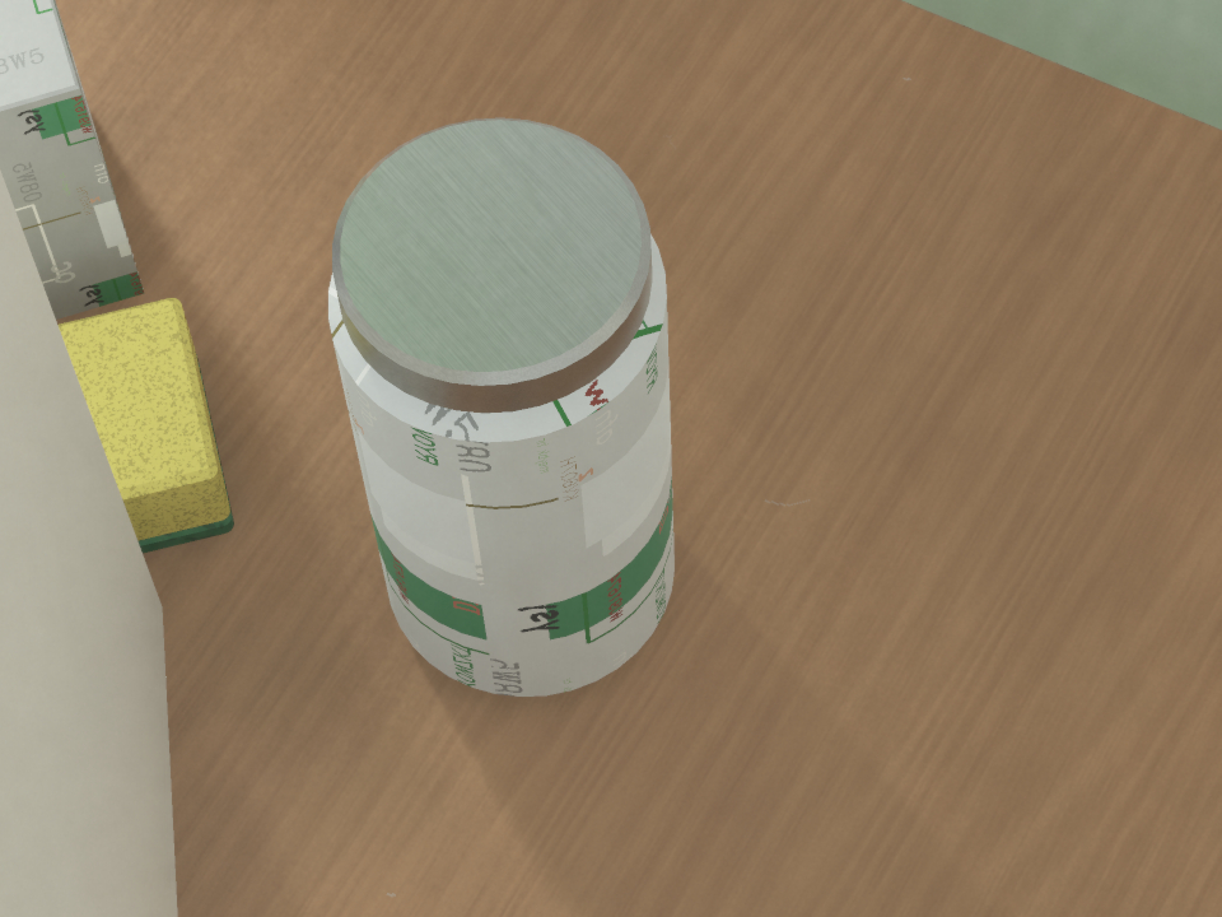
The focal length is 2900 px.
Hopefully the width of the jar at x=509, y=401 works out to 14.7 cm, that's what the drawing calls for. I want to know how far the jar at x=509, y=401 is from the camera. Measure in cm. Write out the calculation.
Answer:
True size ≈ 7.0 cm
Opposite edges: (349, 413), (668, 401)
Size in pixels = √((668 - 349)² + (413 - 401)²) = 319 px
Depth = focal length × true size / size in pixels = 2900 × 7.0 / 319 = 63.6 cm
